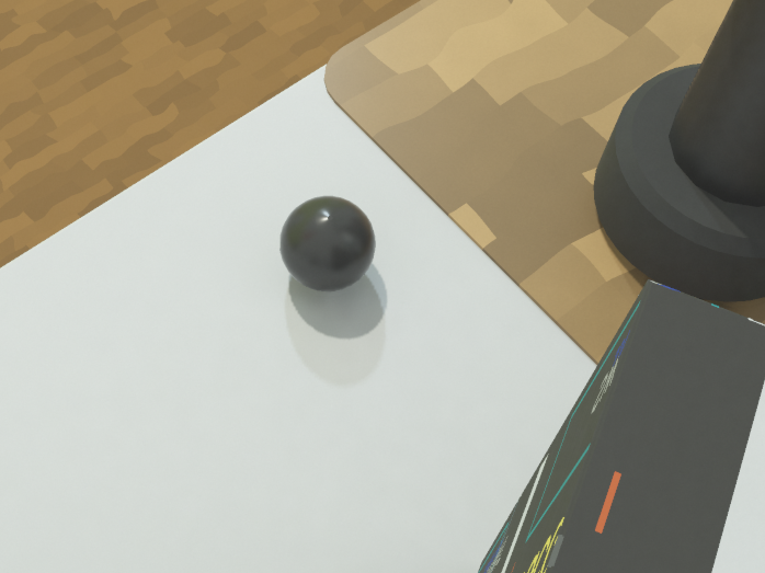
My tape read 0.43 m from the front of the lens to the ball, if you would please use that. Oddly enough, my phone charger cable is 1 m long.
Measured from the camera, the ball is 0.43 m away.
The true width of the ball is 0.036 m.
